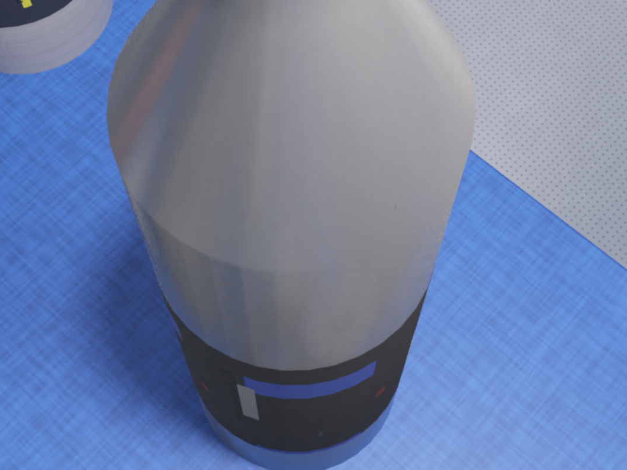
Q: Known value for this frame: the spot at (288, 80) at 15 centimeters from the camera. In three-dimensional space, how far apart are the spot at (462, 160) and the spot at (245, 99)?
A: ~4.5 centimeters.
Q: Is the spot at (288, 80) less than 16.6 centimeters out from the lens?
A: Yep.
